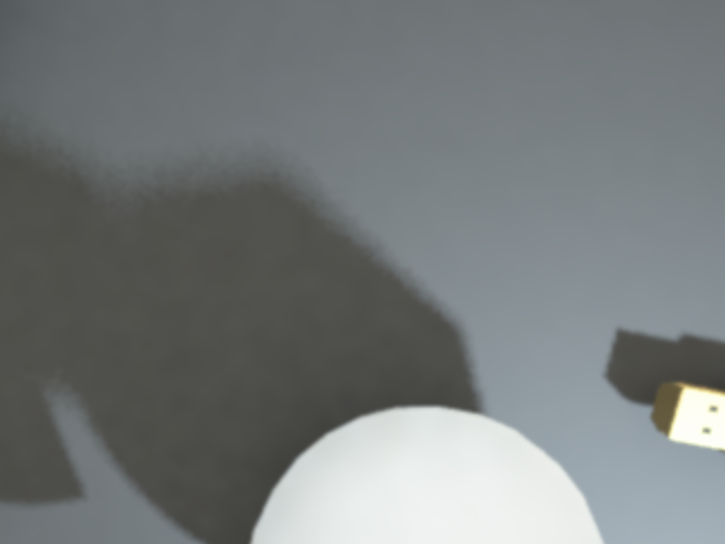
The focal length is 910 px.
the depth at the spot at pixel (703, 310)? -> 15 centimeters.
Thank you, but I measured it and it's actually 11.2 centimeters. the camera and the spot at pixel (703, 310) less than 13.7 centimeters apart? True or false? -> True.
